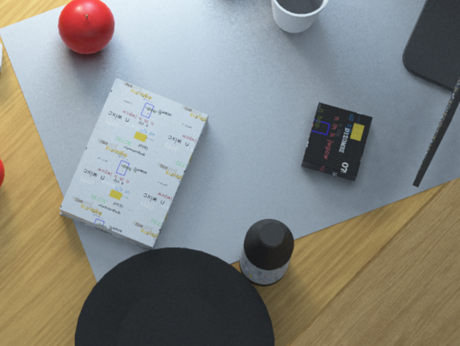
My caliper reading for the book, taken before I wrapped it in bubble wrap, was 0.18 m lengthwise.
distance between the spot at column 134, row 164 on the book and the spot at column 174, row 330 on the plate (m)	0.2
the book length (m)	0.18
